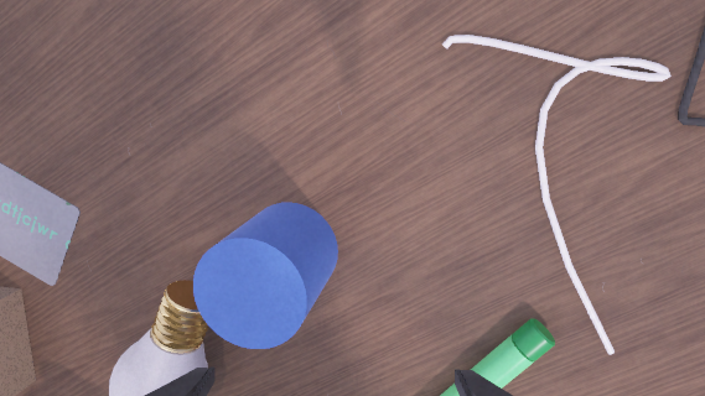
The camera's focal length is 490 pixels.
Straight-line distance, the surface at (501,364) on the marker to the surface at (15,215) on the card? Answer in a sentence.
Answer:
In the real scene, the surface at (501,364) on the marker and the surface at (15,215) on the card are separated by 27.1 centimeters, point to point.
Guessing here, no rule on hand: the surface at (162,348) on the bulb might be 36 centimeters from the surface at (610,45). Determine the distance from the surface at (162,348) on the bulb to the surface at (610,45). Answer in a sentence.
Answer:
The vector from the surface at (162,348) on the bulb to the surface at (610,45) has a length of 24 centimeters.
